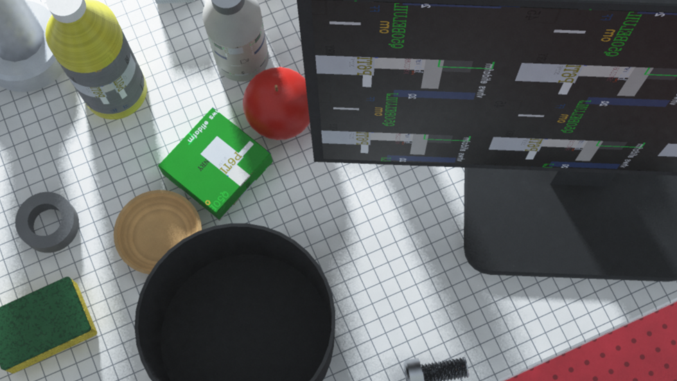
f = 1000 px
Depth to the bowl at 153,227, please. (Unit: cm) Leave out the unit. 97
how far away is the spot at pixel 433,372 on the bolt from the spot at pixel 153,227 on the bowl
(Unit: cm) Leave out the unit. 30
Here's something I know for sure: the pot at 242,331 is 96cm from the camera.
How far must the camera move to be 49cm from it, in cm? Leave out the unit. 47
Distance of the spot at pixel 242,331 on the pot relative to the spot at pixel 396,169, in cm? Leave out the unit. 22
